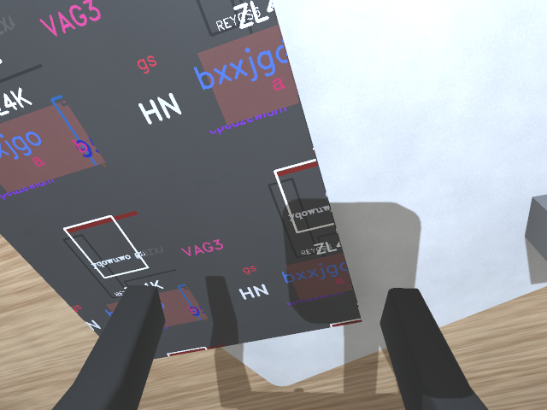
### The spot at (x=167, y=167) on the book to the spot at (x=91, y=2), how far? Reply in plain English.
The direct distance between the spot at (x=167, y=167) on the book and the spot at (x=91, y=2) works out to 6.5 cm.

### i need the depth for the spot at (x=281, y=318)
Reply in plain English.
The depth of the spot at (x=281, y=318) is 21 cm.

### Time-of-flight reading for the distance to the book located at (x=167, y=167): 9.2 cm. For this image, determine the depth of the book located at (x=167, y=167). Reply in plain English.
The range from the camera to the book located at (x=167, y=167) is 9.2 cm.

